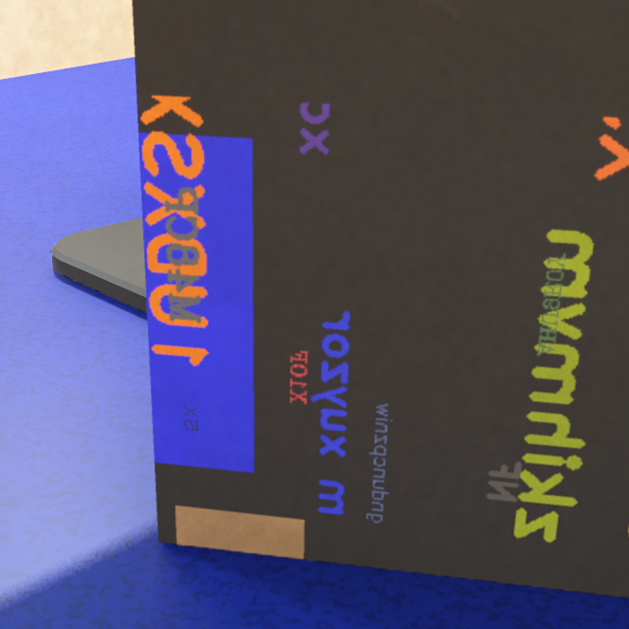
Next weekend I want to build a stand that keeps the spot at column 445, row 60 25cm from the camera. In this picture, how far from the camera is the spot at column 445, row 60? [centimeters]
20.2cm

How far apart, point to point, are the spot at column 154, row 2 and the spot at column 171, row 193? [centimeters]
3.9cm

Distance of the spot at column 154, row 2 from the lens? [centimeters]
20.8cm

